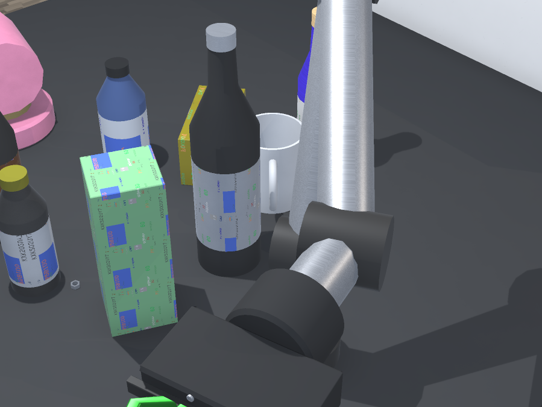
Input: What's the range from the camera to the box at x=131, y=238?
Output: about 91.1 cm
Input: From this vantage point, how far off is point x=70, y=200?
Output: about 117.3 cm
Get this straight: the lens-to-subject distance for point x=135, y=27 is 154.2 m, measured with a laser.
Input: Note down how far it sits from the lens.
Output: It looks closer to 154.2 cm, so I'd double-check that 154.2 m.
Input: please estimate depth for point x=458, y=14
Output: about 144.2 cm
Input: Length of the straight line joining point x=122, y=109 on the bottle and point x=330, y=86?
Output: about 46.8 cm
